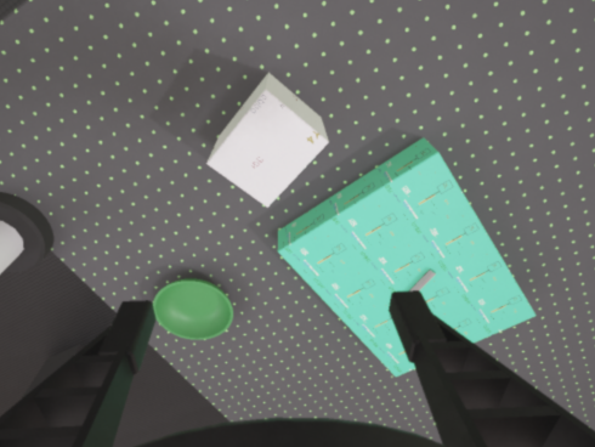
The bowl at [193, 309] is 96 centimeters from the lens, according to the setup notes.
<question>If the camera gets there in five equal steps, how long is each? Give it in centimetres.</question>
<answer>19.2 cm</answer>
